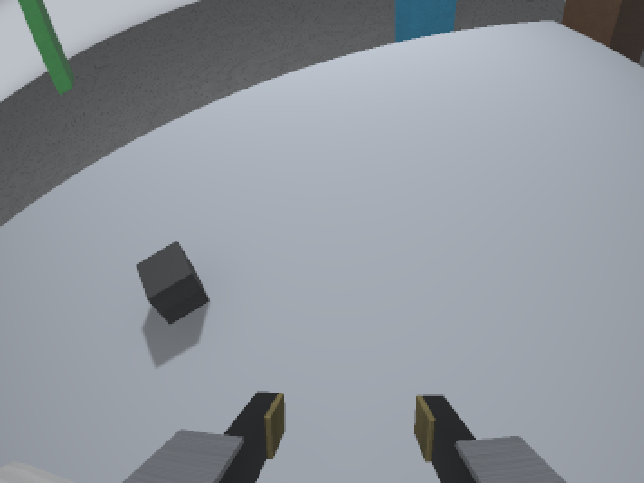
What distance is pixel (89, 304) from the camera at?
21.6 centimeters.
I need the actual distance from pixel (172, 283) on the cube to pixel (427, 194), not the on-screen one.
16.8 centimeters.
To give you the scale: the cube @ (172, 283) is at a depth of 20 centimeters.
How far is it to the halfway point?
10 centimeters.
